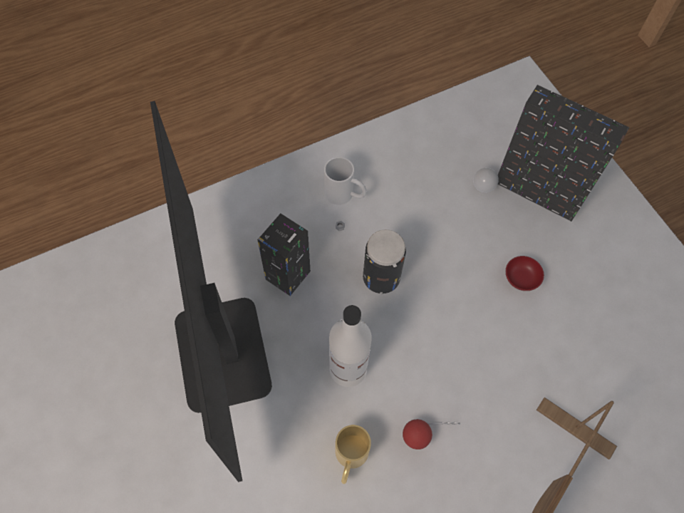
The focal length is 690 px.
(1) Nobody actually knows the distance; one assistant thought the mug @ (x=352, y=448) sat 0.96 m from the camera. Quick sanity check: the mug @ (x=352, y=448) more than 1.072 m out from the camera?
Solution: Yes.
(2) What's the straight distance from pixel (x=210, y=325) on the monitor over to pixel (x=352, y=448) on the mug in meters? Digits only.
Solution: 0.376
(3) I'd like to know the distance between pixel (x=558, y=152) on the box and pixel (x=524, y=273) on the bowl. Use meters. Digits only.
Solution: 0.27
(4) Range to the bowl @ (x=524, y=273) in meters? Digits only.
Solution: 1.503
